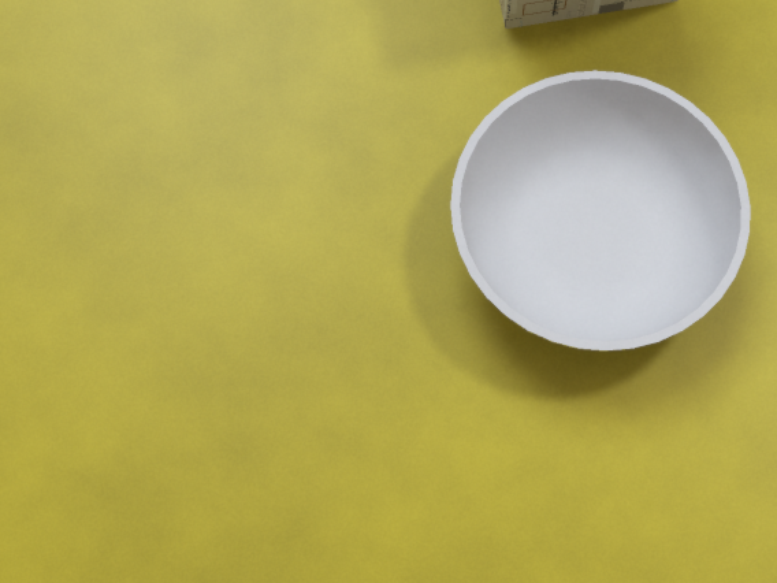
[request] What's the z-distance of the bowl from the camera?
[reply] Maybe 47.1cm.
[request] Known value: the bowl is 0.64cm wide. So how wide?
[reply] Roughly 9.8cm. The 0.64cm figure must have the wrong number or unit.
